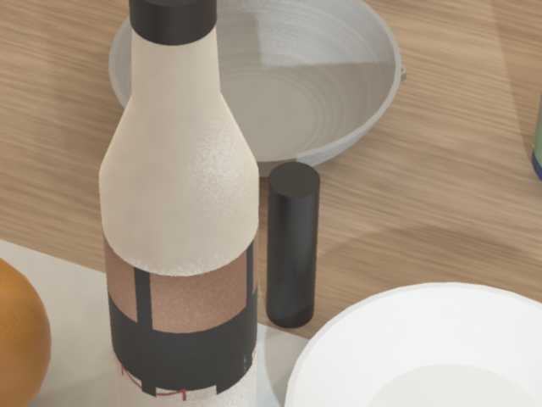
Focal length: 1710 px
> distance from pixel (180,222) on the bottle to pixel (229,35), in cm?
28.8 cm.
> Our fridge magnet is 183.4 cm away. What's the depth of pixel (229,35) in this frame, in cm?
89.1 cm.
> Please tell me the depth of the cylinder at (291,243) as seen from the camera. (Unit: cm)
73.1 cm.
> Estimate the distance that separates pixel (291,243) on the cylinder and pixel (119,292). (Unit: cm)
9.9 cm.
